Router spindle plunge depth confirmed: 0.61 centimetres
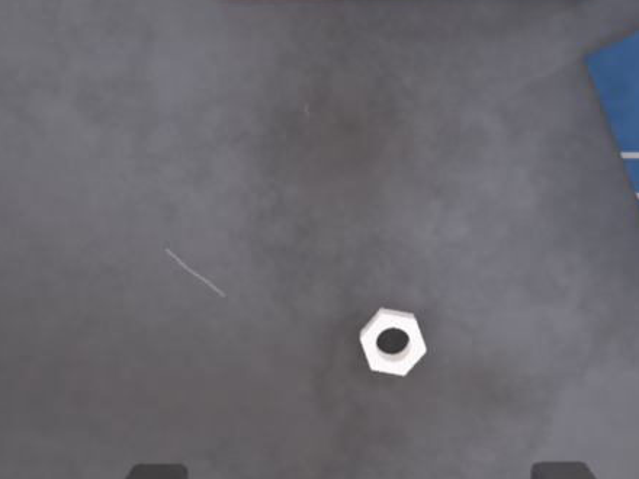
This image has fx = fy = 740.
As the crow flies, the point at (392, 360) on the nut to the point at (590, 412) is 6.1 centimetres.
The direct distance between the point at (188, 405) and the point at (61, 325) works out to 4.3 centimetres.
